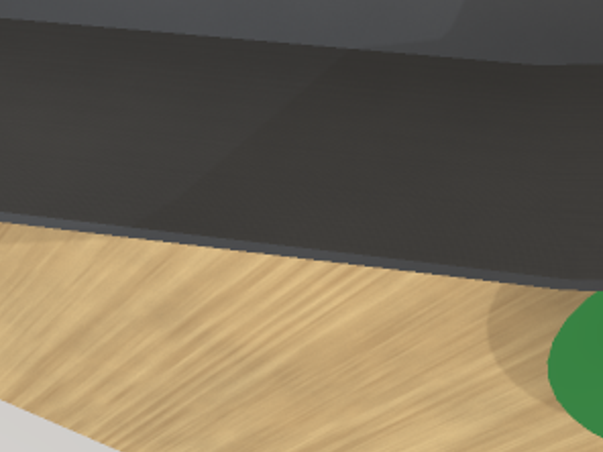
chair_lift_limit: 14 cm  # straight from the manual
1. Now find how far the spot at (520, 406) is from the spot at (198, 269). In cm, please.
14 cm.
